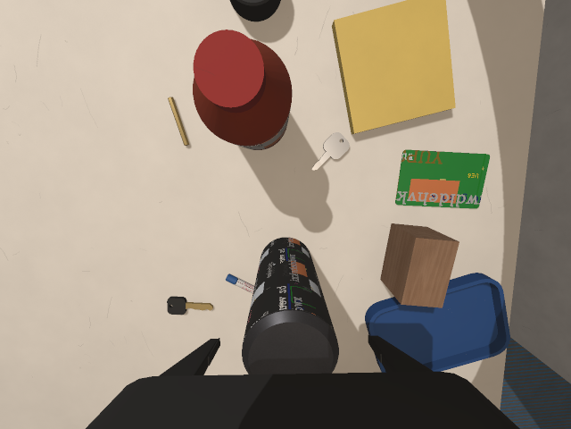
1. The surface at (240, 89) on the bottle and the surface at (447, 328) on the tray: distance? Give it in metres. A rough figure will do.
It comes to 0.32 metres.
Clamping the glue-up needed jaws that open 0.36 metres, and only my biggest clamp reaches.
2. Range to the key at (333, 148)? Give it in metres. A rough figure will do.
Looks like 0.24 metres.
